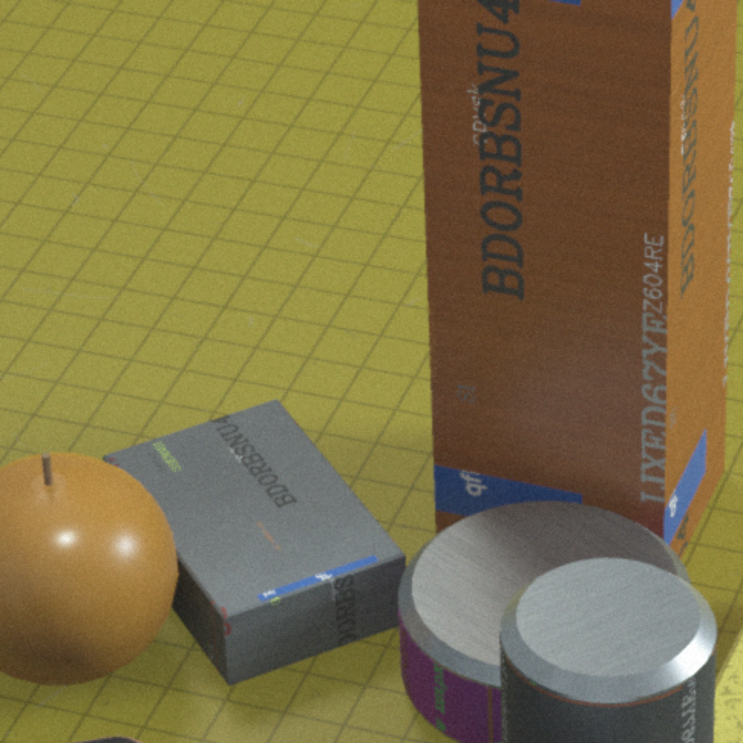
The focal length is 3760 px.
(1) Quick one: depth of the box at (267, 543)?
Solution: I'd say 1117mm.
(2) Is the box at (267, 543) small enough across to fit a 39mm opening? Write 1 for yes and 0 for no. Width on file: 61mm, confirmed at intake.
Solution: 0
